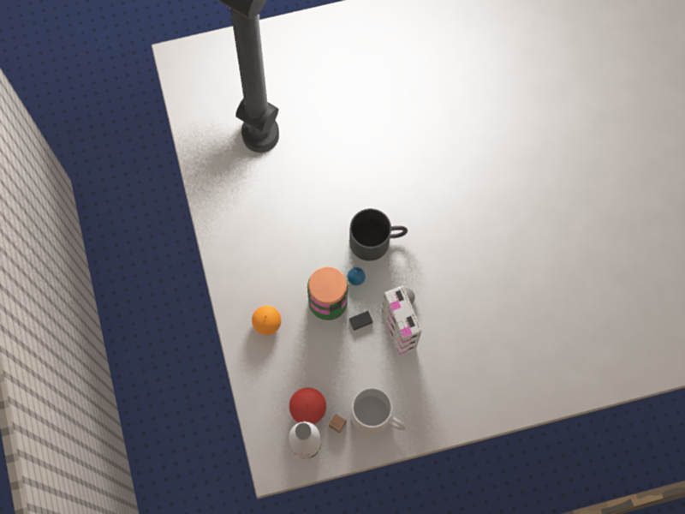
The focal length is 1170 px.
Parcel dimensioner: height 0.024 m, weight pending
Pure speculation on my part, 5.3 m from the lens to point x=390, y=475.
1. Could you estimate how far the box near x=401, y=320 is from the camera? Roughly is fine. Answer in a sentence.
Along the camera's viewing axis, the box near x=401, y=320 is 2.3 m out.
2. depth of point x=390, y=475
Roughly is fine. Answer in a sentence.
The range from the camera to point x=390, y=475 is 3 m.
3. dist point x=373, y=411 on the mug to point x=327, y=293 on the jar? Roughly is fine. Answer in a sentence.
The direct distance between point x=373, y=411 on the mug and point x=327, y=293 on the jar works out to 0.3 m.
